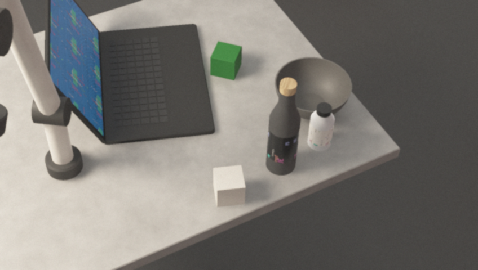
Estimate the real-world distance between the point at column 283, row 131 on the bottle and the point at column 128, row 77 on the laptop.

The distance from the point at column 283, row 131 on the bottle to the point at column 128, row 77 on the laptop is 0.43 m.

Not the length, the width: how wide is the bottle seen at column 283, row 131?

For the bottle seen at column 283, row 131, the width is 0.06 m.

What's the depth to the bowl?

The depth of the bowl is 1.71 m.

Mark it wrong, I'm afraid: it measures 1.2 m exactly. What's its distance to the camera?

The camera is separated from the bowl by 1.2 m.

